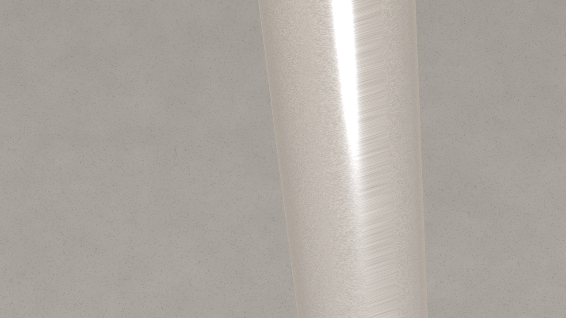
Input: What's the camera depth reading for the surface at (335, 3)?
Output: 27.2 in.
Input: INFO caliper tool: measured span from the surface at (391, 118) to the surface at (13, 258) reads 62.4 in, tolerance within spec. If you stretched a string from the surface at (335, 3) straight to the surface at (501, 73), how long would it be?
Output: 71.6 in.
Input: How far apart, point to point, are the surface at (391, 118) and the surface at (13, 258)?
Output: 62.4 in.
